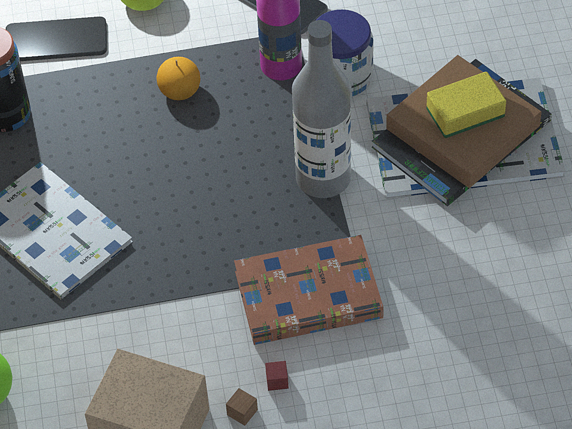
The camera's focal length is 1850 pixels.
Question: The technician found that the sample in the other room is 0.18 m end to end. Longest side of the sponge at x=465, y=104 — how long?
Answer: Roughly 0.1 m

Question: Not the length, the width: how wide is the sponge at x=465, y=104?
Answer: Roughly 0.07 m

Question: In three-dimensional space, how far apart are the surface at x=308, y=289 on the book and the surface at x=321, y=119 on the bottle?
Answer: Roughly 0.22 m

